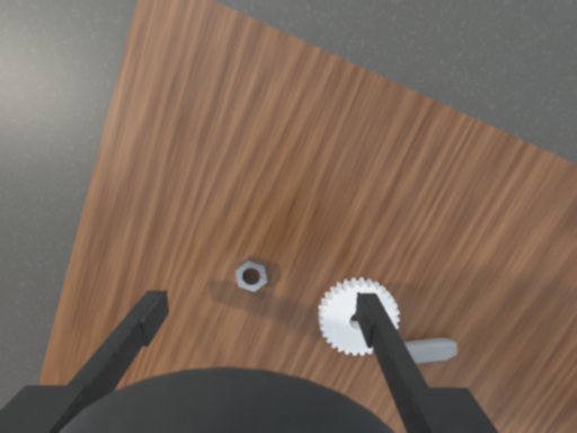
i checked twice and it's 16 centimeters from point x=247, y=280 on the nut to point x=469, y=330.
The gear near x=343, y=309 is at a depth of 20.5 centimeters.
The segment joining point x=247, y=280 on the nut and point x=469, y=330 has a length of 16 centimeters.
